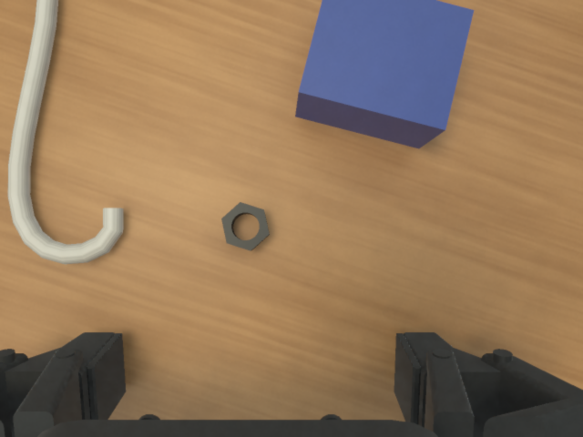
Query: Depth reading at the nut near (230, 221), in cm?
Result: Its depth is about 14.6 centimetres.
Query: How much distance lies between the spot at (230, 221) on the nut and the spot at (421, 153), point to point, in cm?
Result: Roughly 6.3 centimetres.
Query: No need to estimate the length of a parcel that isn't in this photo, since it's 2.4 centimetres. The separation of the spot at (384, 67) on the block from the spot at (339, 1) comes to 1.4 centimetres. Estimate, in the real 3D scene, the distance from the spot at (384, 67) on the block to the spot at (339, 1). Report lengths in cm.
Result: Using the given value, 1.4 centimetres.
